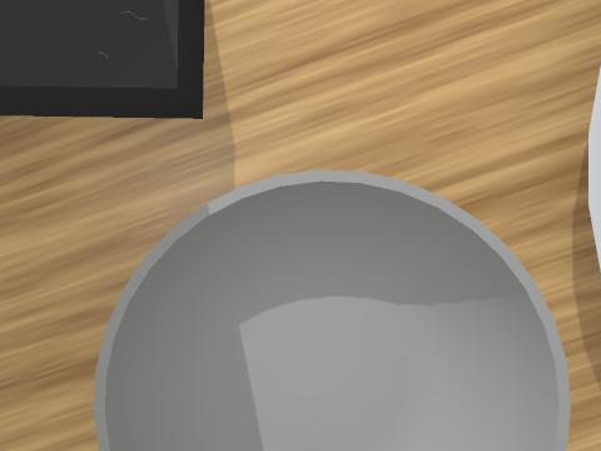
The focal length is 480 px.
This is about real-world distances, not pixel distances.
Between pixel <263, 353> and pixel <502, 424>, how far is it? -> 0.071 m
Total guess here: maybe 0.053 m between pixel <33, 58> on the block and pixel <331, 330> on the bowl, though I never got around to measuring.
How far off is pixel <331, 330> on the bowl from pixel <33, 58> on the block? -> 0.111 m
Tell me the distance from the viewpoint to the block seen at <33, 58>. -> 0.11 m
